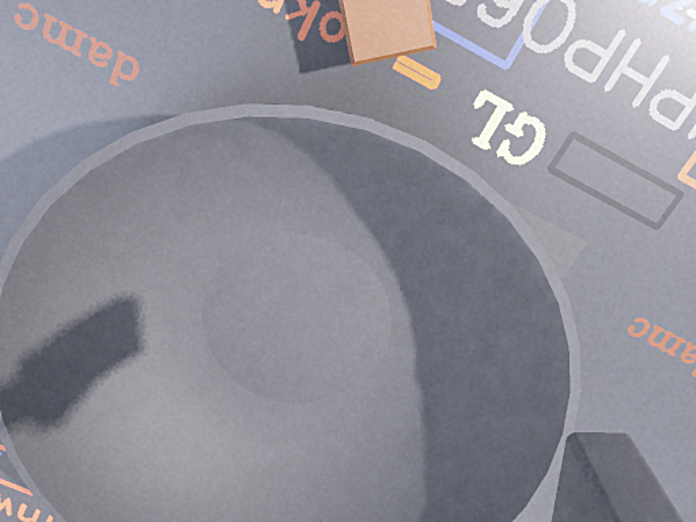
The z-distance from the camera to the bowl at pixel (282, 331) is 24 cm.
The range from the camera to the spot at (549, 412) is 20 cm.
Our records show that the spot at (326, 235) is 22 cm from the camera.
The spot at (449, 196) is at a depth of 19 cm.
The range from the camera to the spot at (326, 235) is 22 cm.
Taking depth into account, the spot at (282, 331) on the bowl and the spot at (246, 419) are 4 cm apart.
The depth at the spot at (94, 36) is 20 cm.
